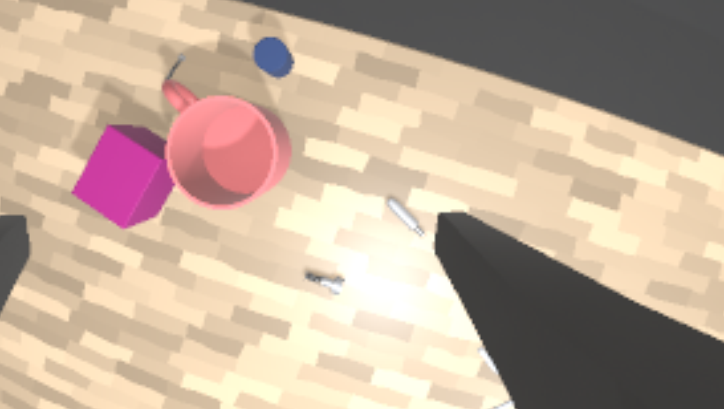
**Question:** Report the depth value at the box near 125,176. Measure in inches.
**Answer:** 15.8

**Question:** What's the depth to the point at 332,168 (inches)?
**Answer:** 19

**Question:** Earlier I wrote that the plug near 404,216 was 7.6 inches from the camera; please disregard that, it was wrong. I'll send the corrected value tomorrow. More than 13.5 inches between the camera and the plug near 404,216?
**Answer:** yes

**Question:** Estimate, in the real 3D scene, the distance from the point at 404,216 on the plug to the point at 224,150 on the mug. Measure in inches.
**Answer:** 6.4

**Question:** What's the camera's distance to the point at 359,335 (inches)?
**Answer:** 19.7

